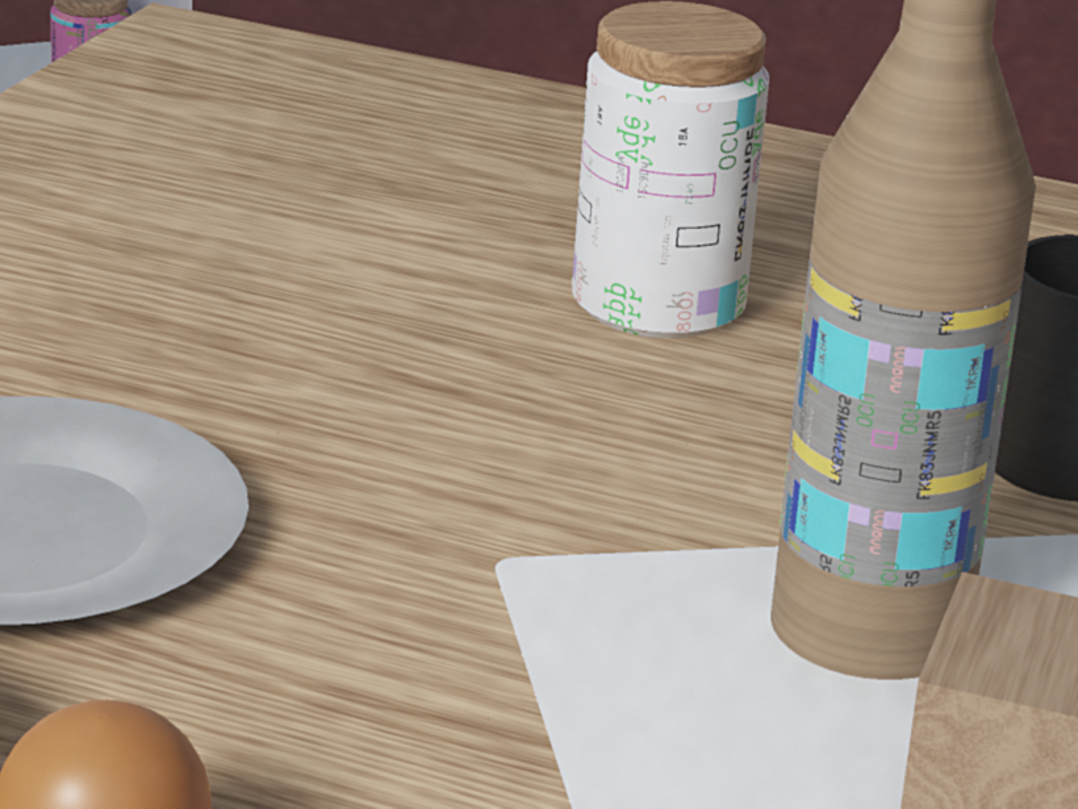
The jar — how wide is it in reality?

about 80 mm

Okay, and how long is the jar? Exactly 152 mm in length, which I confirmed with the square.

152 mm

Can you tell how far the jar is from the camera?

about 1262 mm

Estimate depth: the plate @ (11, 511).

about 1110 mm

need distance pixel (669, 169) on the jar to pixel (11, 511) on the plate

about 331 mm

